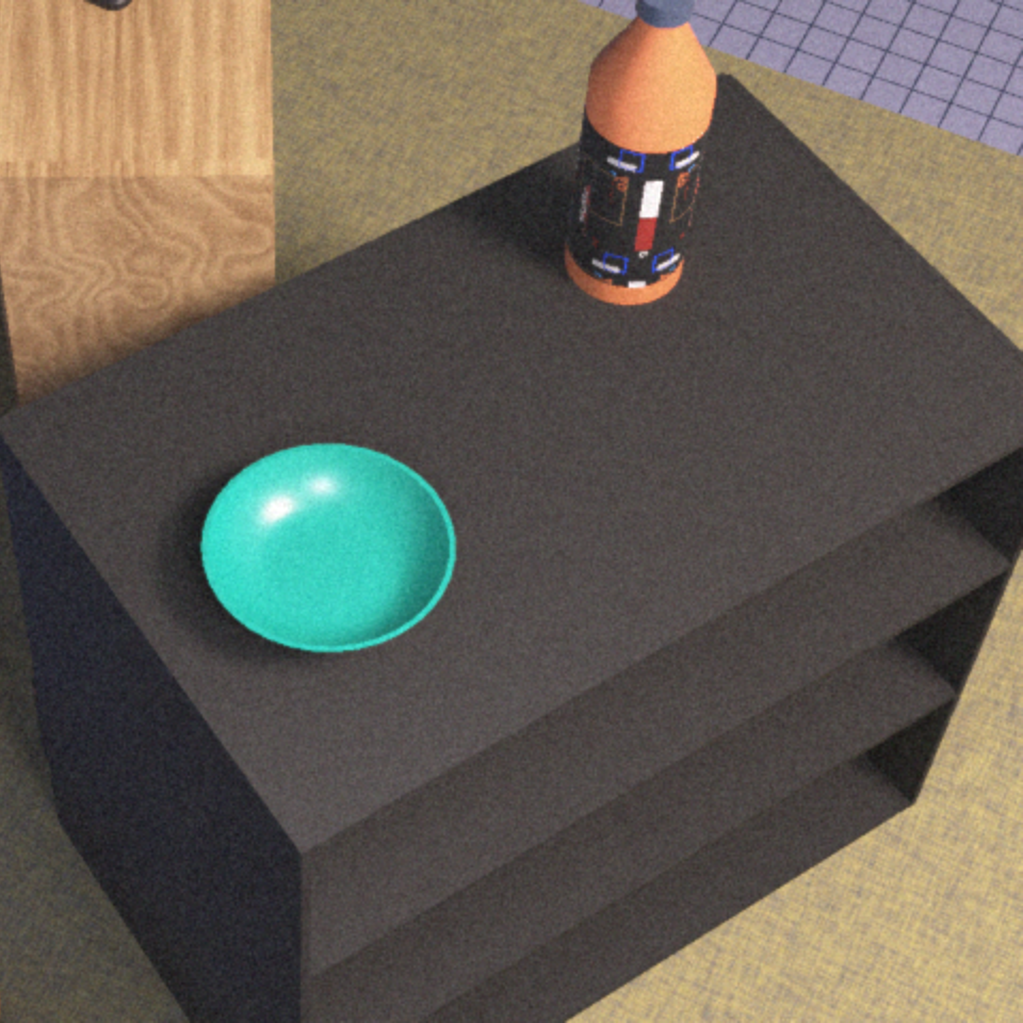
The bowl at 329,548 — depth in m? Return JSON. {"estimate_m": 1.3}
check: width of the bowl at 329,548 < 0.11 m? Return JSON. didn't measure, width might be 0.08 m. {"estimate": false}
